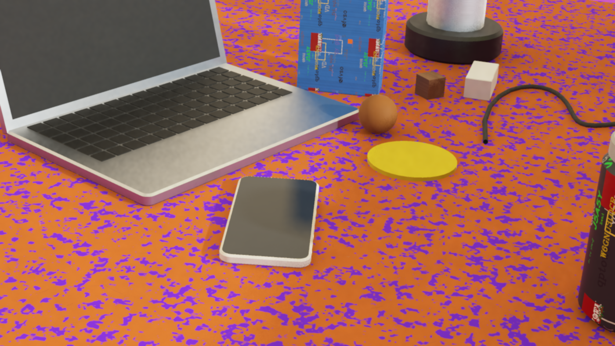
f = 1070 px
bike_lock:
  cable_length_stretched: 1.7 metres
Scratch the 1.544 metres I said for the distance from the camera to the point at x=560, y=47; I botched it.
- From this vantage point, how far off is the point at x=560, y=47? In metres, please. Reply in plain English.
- 1.39 metres or so.
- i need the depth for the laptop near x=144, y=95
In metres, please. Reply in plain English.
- Looks like 1.126 metres.
